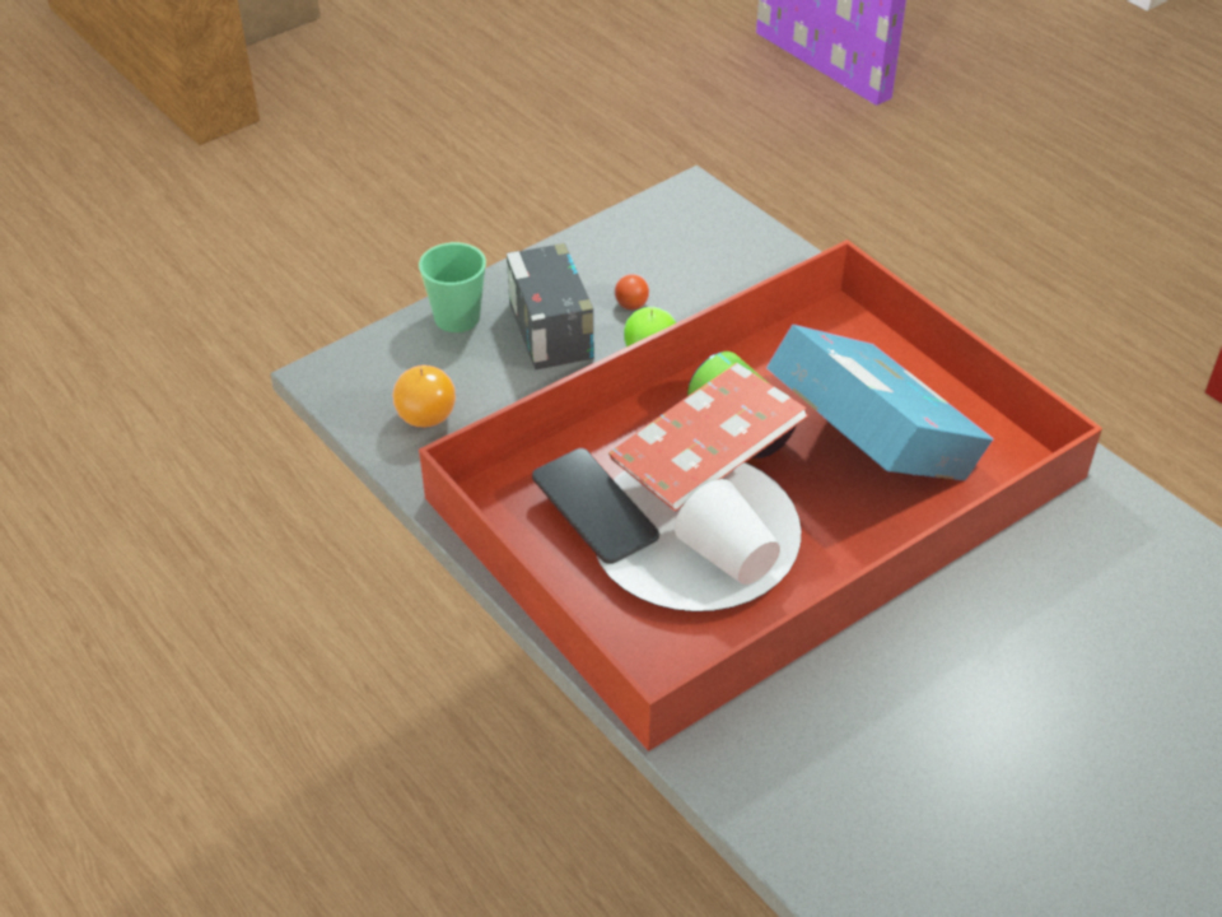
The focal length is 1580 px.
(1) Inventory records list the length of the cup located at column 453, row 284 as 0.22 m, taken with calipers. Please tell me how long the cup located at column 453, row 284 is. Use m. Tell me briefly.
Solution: No need to estimate: it's 0.22 m.
